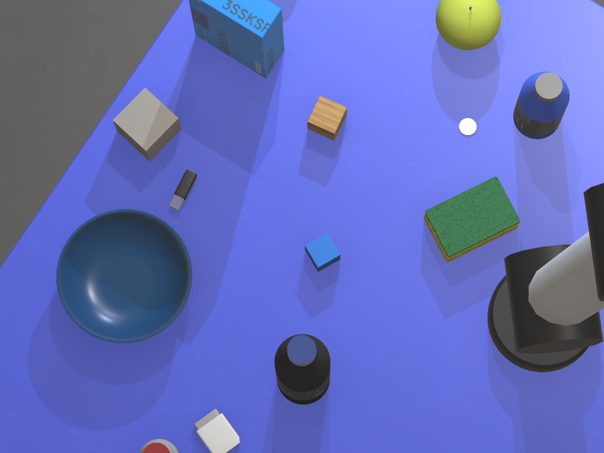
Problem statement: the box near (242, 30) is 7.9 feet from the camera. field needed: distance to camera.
7.9 feet from the camera.

